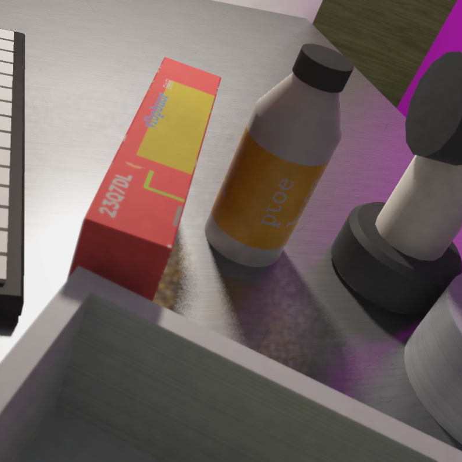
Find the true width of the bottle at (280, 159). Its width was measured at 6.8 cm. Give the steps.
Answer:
Real span = 6.8 cm (from the question)
Answer: 6.8 cm
